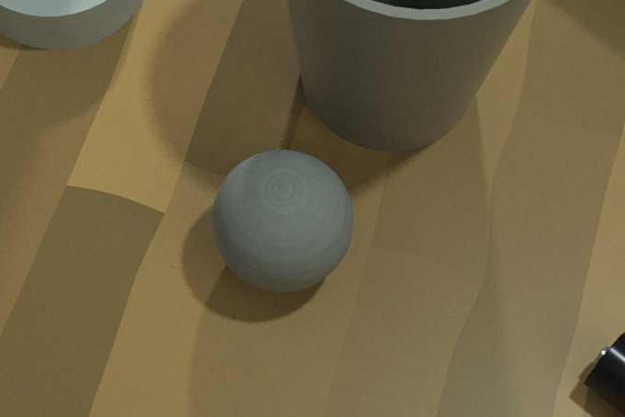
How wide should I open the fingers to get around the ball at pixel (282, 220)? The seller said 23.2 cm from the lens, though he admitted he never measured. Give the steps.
Depth ≈ 37.8 cm
Edge pixels: (212, 220), (353, 220)
Span in the image = 353 - 212 = 141 px
Focal length ≈ 1380 px
Actual span = depth * span in the image / focal length = 37.8 * 141 / 1380 = 3.9 cm
